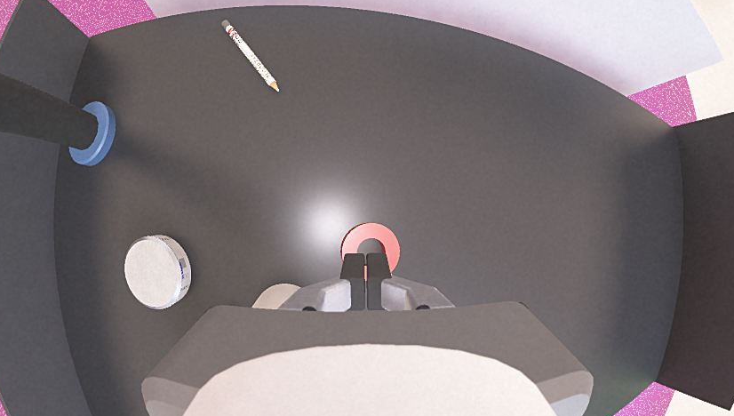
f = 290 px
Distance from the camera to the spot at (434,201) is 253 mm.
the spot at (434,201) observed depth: 253 mm
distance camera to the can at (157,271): 185 mm
